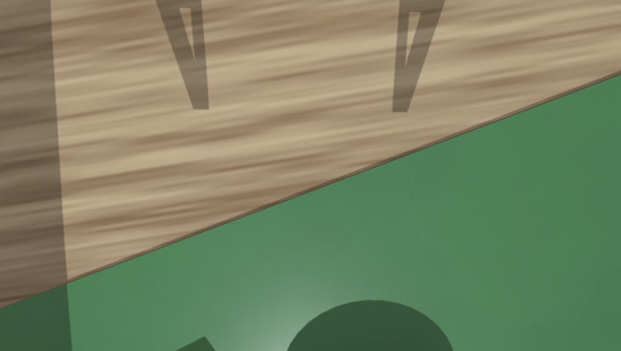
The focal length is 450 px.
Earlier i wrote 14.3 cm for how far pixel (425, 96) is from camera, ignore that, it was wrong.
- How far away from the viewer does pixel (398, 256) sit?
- Approx. 14.8 cm
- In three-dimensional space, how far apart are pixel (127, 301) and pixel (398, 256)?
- Approx. 9.2 cm
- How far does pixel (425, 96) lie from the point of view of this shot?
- Approx. 13.4 cm
